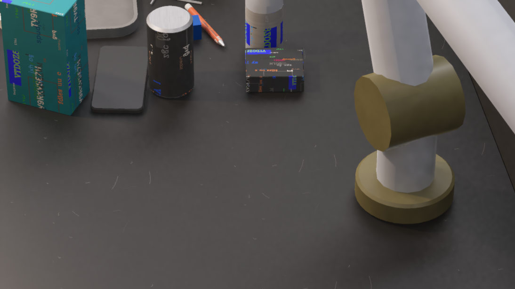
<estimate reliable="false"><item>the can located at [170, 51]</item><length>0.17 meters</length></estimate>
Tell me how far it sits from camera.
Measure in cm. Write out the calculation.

Actual span ≈ 13.3 cm
Opposite edges: (169, 6), (172, 97)
Span in pixels = √((172 - 169)² + (97 - 6)²) = 91 px
Focal length ≈ 2120 px
Depth = focal length × actual span / span in pixels = 2120 × 13.3 / 91 = 309.8 cm
